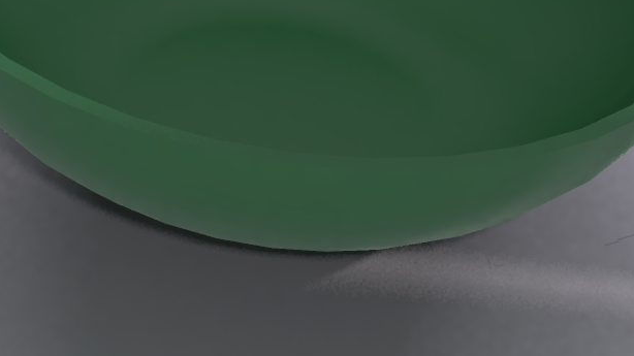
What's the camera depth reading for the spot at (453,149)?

Close to 0.389 meters.

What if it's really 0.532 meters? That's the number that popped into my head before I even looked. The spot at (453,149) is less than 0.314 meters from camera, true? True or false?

False

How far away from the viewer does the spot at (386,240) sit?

The depth is 0.34 meters.

